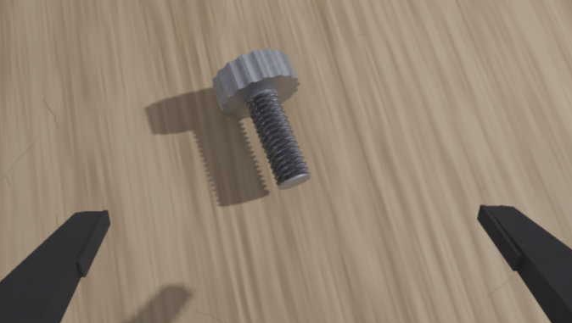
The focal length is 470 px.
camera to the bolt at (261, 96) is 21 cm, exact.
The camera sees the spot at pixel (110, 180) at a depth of 23 cm.
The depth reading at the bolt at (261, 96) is 21 cm.
